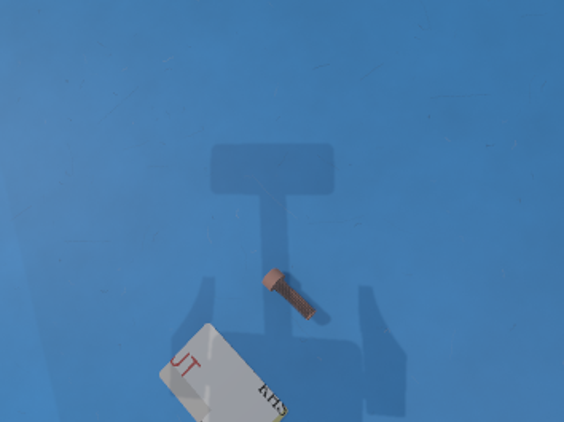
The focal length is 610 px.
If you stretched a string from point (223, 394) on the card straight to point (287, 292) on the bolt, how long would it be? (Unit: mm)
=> That's roughly 87 millimetres.
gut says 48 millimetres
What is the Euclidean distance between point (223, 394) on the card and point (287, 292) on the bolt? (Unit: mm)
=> Somewhere around 87 millimetres.
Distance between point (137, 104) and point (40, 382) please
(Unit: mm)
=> My estimate is 233 millimetres.
